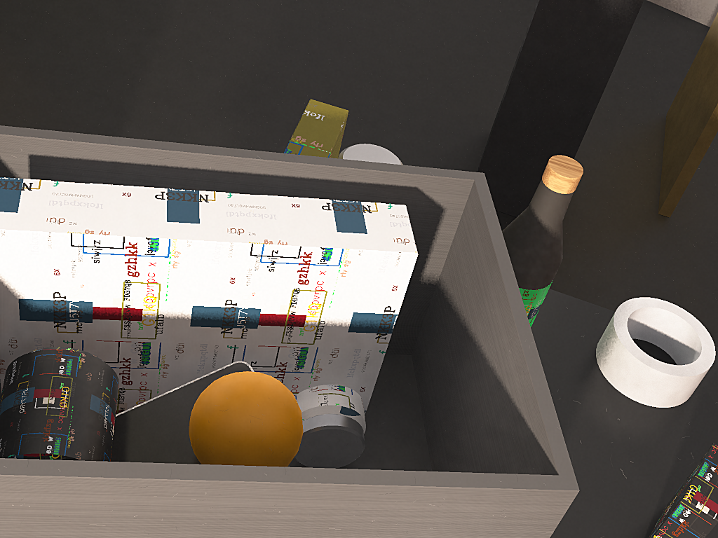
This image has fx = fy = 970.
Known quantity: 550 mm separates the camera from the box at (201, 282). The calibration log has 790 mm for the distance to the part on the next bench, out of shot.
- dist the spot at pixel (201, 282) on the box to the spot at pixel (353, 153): 234 mm.
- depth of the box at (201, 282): 550 mm.
